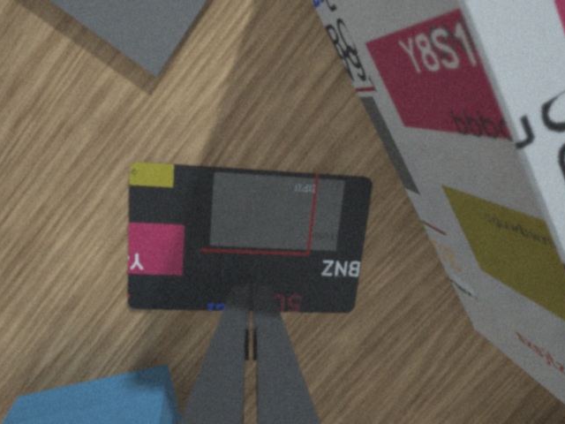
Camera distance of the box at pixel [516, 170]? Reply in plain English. Roughly 90 millimeters.
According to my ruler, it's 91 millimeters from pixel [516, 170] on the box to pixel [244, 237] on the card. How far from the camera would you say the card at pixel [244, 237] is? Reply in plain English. 156 millimeters.
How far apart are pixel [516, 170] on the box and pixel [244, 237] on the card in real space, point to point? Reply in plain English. That's given as 91 millimeters.
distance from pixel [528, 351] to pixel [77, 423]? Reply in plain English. I get 146 millimeters.
